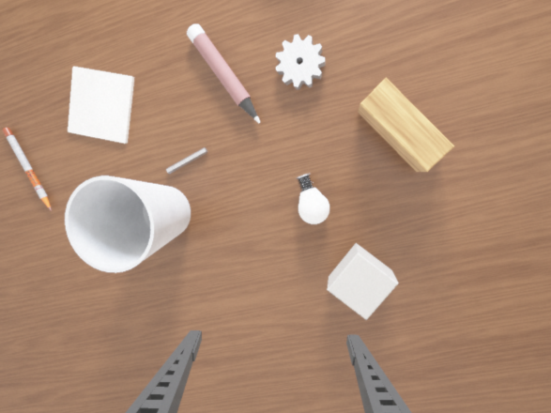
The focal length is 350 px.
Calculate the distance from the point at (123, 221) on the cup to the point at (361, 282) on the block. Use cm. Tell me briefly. The distance is about 27 centimeters.
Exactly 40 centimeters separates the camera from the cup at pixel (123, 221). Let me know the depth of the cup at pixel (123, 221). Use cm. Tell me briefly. According to the information above, 40 centimeters.
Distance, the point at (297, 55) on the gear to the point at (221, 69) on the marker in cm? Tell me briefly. I get 8 centimeters.
